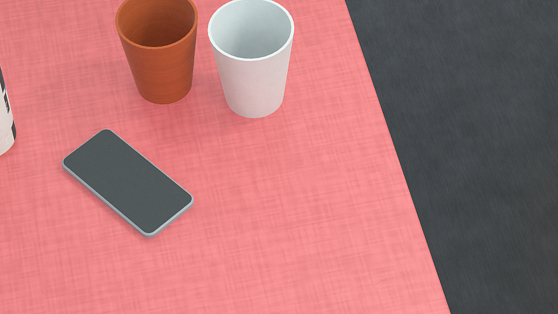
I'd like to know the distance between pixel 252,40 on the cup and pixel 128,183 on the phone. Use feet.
0.7

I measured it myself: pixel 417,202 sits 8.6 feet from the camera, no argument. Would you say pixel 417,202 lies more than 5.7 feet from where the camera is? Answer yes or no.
Yes.

